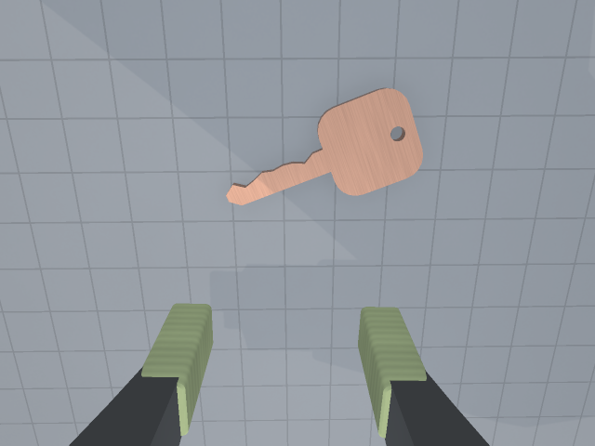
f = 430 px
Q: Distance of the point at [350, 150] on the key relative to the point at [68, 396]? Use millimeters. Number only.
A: 126
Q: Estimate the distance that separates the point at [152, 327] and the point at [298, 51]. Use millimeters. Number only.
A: 96
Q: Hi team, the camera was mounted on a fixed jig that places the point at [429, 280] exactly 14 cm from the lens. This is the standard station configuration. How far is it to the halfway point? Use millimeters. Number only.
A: 70
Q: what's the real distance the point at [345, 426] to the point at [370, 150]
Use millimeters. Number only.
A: 103
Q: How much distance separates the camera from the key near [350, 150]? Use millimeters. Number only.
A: 122
